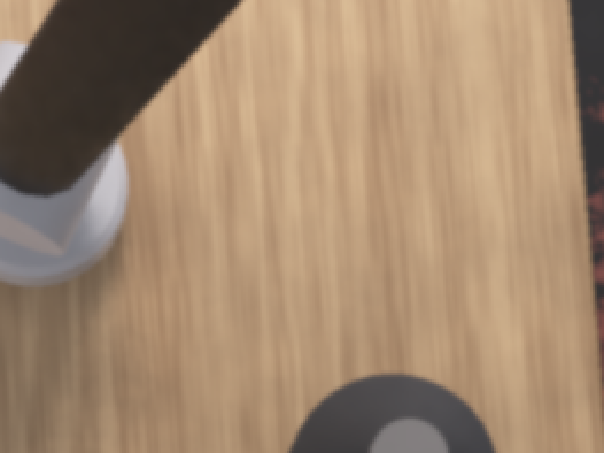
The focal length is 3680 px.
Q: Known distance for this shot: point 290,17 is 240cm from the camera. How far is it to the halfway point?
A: 120cm
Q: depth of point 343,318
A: 237cm
